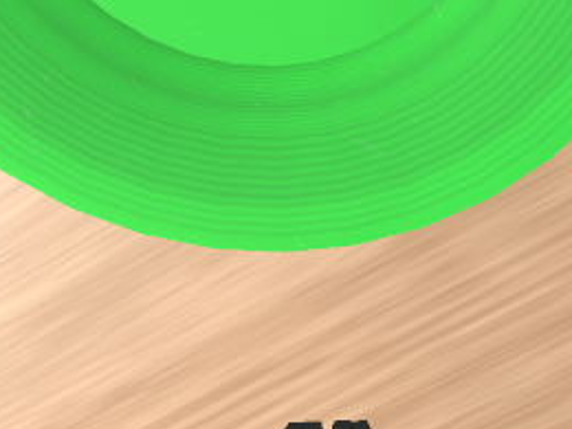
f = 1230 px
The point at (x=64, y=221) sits 29.1 centimeters from the camera.
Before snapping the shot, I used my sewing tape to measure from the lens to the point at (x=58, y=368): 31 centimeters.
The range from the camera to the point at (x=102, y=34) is 26.3 centimeters.
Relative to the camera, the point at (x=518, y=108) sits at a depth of 25.2 centimeters.
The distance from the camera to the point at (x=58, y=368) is 31 centimeters.
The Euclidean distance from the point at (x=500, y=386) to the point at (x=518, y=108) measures 8 centimeters.
